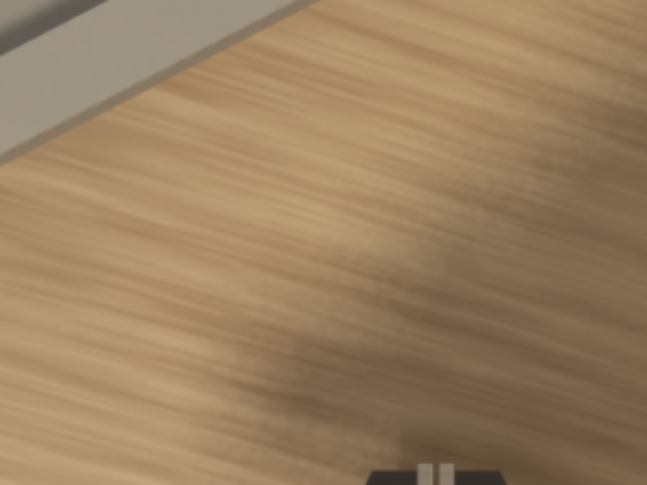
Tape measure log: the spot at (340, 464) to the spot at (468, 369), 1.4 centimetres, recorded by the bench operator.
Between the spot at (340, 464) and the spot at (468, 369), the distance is 1.4 centimetres.
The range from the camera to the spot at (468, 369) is 10.9 centimetres.
